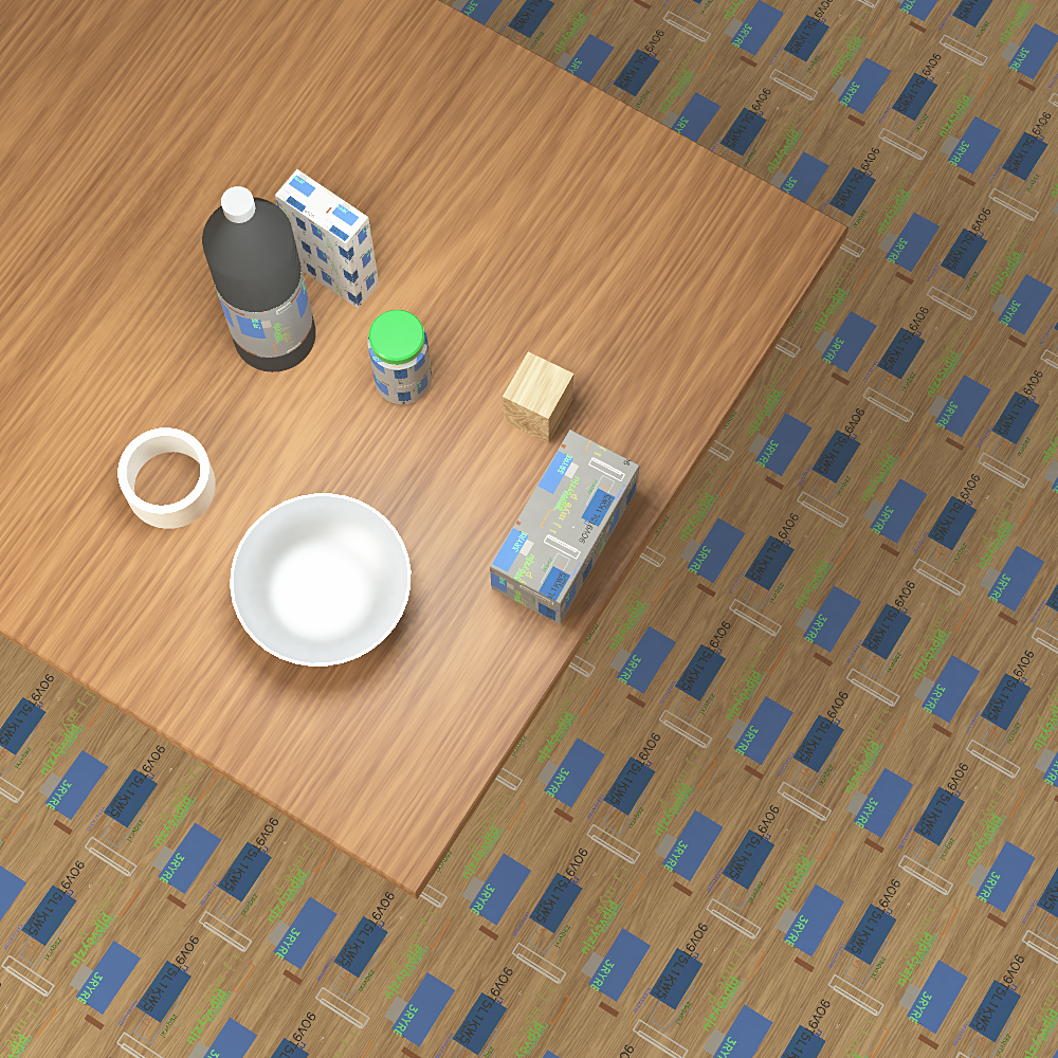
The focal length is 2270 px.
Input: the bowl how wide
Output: around 0.6 ft
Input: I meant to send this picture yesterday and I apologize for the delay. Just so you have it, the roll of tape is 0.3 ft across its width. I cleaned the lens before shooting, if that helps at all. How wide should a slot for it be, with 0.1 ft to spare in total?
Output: 0.4 ft
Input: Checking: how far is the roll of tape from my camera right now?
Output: around 7.8 ft
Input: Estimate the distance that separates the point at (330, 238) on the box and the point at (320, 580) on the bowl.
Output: around 1.1 ft
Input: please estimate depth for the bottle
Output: around 7.2 ft
